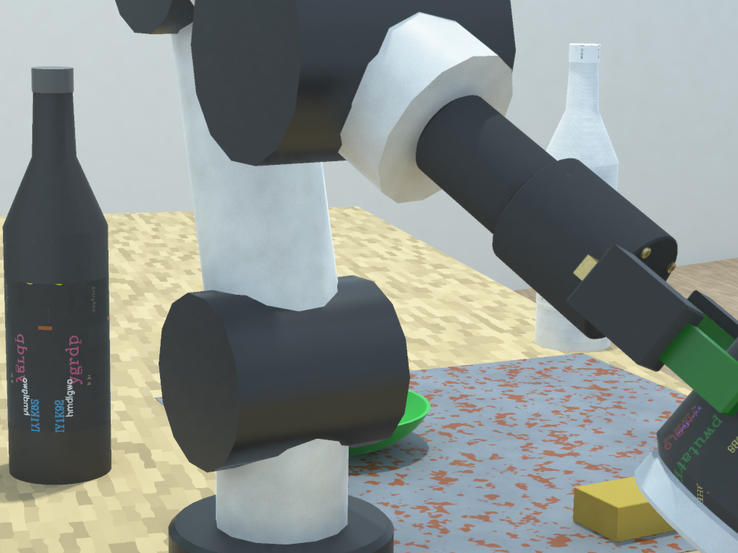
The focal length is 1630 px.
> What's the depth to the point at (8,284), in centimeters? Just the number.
117
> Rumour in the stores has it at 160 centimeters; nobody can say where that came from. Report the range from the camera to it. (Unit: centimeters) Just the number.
117
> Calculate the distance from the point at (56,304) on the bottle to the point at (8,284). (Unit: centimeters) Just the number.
4
